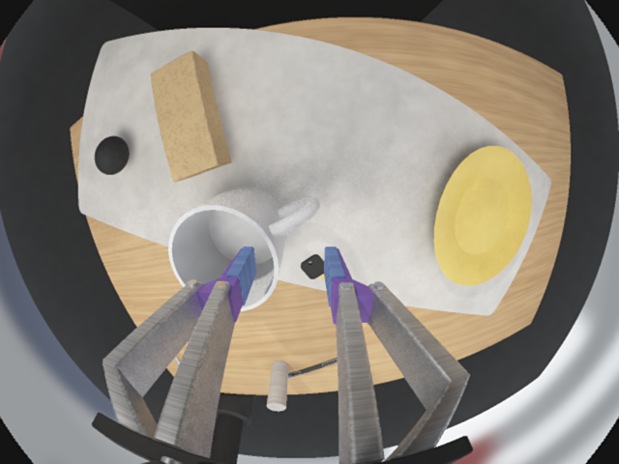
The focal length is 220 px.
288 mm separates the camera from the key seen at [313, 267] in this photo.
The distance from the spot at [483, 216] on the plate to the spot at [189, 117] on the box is 400 mm.
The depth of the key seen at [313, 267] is 288 mm.
